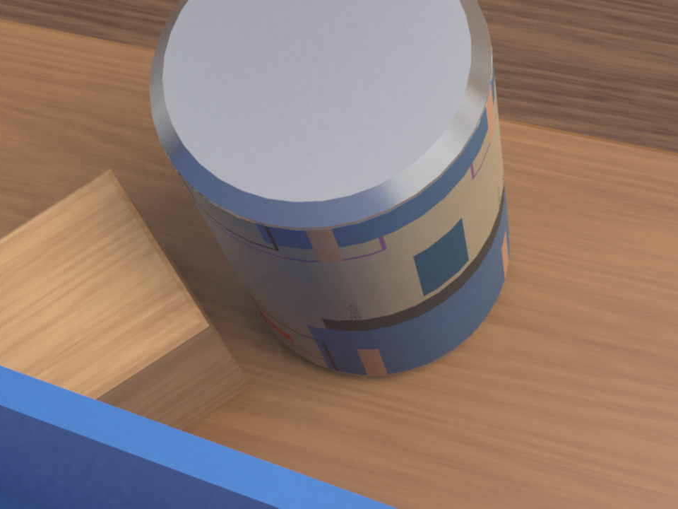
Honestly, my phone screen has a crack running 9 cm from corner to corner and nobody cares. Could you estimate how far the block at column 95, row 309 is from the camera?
The block at column 95, row 309 sits about 35 cm away.
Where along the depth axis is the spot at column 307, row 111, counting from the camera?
29 cm, roughly.
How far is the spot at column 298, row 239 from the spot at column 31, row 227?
Roughly 10 cm.
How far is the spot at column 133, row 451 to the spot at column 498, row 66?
I get 126 cm.
